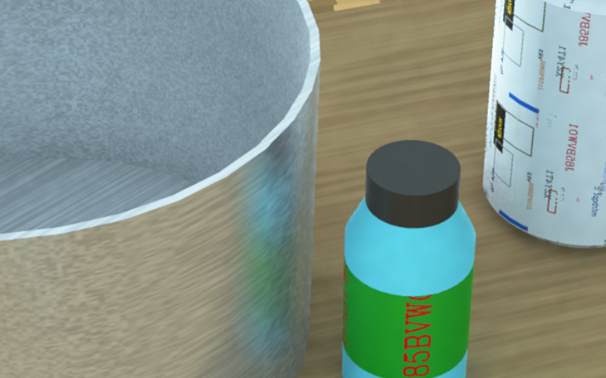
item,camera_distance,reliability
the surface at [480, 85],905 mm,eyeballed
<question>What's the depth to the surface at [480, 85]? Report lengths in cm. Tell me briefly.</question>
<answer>In camera coordinates, the surface at [480, 85] has a depth of 80.1 centimetres.</answer>
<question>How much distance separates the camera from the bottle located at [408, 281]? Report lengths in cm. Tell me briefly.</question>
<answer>The depth of the bottle located at [408, 281] is 60.7 centimetres.</answer>
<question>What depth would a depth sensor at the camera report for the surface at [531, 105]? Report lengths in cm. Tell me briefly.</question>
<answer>Measured from the camera, the surface at [531, 105] is 68 centimetres away.</answer>
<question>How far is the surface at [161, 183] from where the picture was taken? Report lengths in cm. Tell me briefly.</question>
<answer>The camera sees the surface at [161, 183] at a depth of 73.8 centimetres.</answer>
